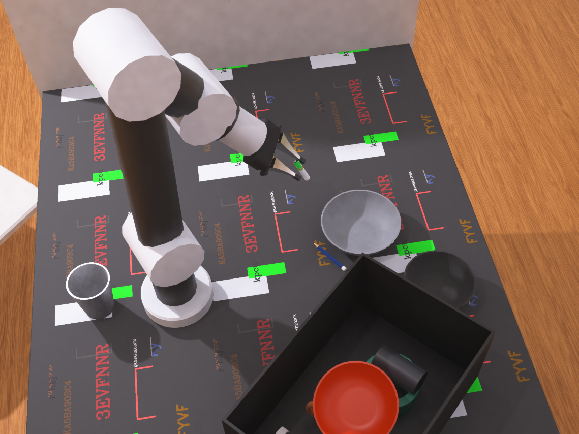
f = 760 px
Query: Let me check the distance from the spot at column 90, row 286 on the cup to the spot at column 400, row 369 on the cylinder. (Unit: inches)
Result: 24 inches.
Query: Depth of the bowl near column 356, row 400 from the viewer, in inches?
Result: 49 inches.
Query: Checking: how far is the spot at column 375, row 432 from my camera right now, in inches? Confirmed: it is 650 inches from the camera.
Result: 650 inches can't be right. It looks like about 47 inches.
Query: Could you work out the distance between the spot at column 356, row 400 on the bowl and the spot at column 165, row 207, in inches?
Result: 17 inches.
